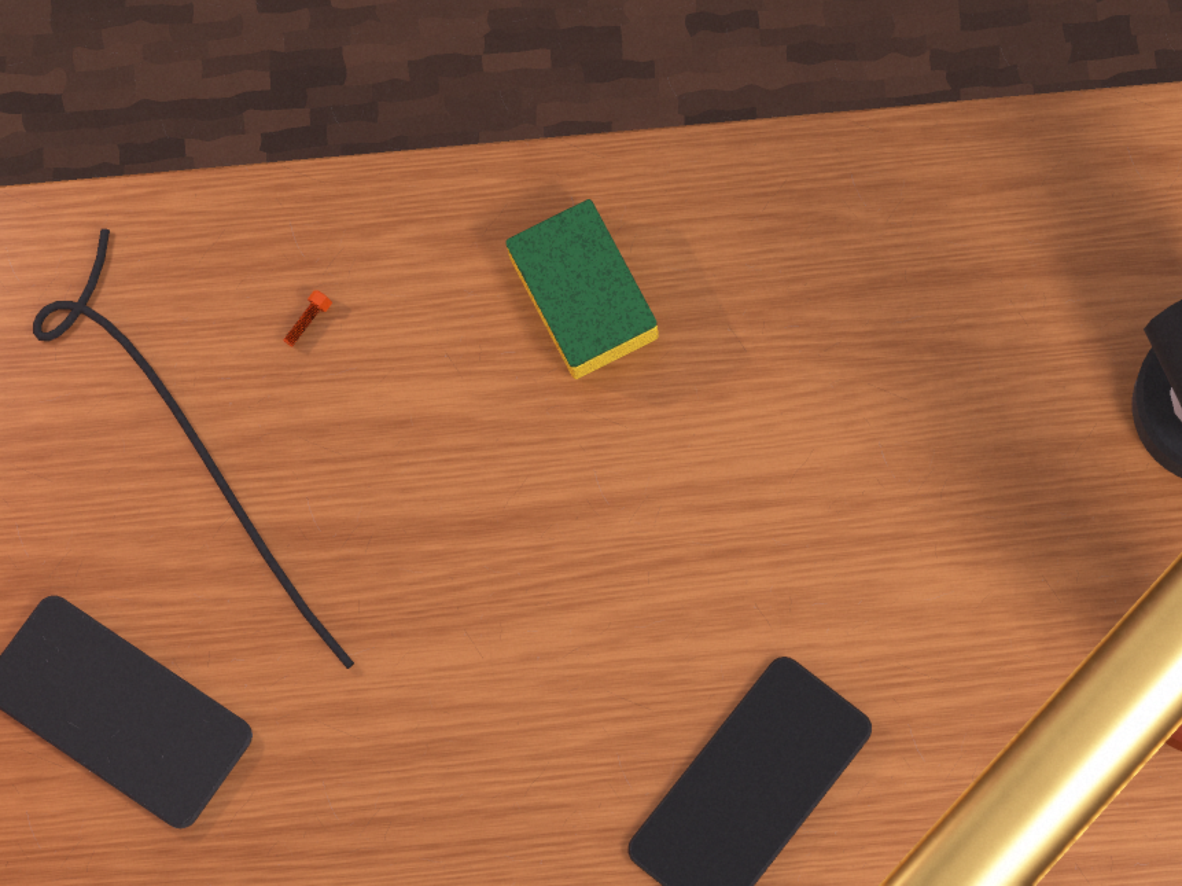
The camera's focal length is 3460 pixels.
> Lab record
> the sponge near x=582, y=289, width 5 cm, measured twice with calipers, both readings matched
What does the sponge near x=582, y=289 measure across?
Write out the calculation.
True size ≈ 5.0 cm (your figure)
There's nothing to calculate: the width is 5.0 cm.
